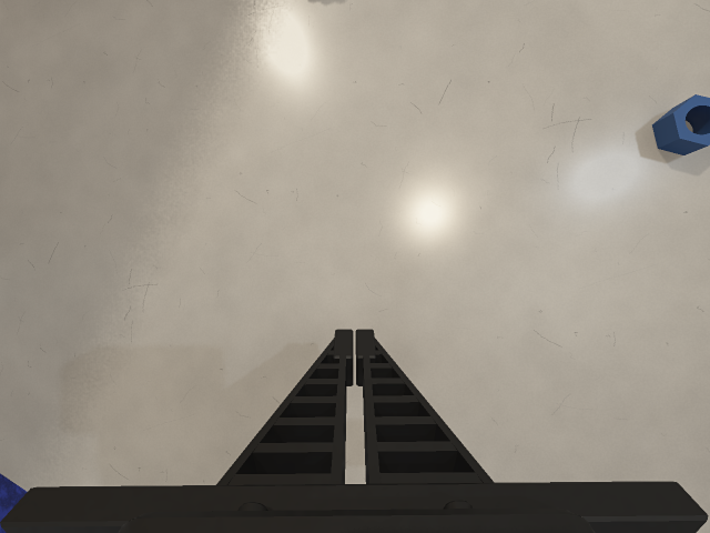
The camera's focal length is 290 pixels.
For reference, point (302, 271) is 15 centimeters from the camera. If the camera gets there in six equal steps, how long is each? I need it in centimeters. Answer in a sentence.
It works out to 2.5 centimeters.
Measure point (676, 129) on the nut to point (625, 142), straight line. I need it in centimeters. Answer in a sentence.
The segment joining point (676, 129) on the nut and point (625, 142) has a length of 1.6 centimeters.
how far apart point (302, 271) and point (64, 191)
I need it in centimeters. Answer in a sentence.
As the crow flies, point (302, 271) to point (64, 191) is 15 centimeters.
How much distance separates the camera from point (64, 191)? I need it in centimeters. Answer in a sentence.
The range from the camera to point (64, 191) is 16.8 centimeters.
